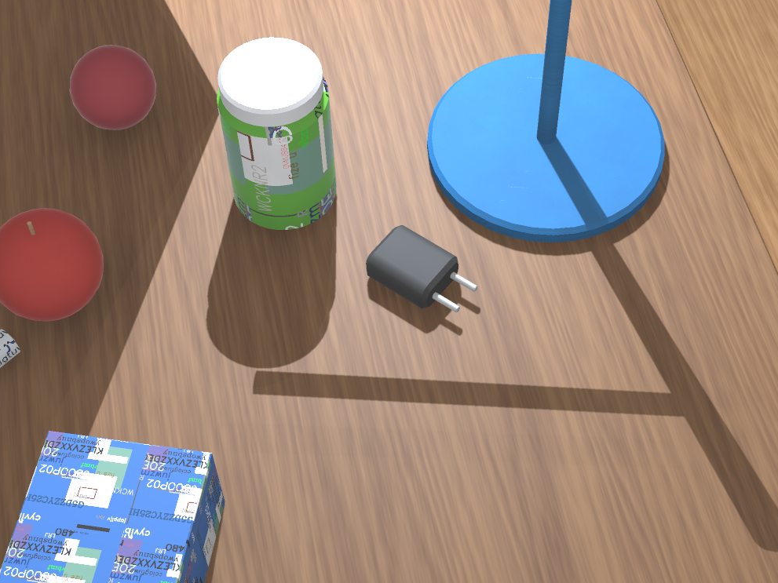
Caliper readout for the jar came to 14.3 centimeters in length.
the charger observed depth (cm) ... 98.4
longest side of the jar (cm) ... 14.3
